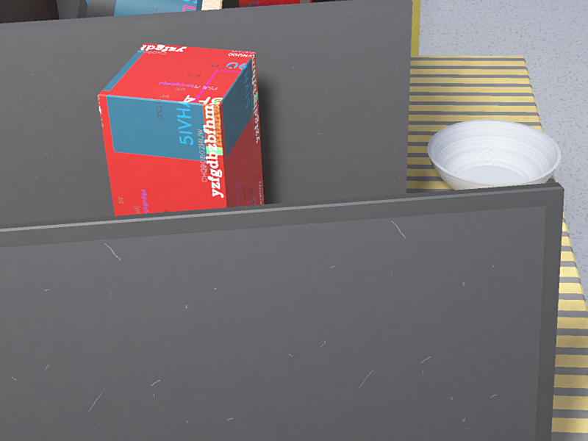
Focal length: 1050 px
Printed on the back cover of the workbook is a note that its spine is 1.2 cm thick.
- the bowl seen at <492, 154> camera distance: 94.7 cm
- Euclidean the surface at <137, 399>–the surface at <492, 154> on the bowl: 50.6 cm
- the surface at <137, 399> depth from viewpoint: 54 cm
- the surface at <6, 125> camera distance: 72.3 cm
